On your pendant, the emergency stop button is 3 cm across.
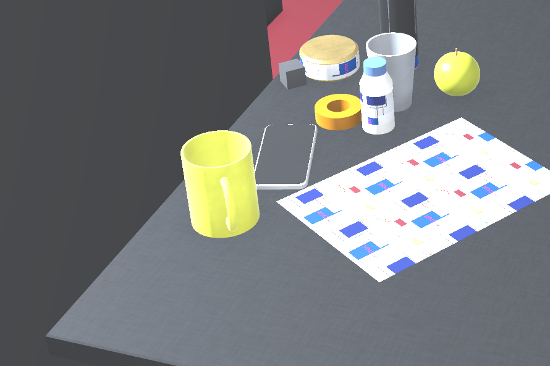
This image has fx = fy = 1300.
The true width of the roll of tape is 6 cm.
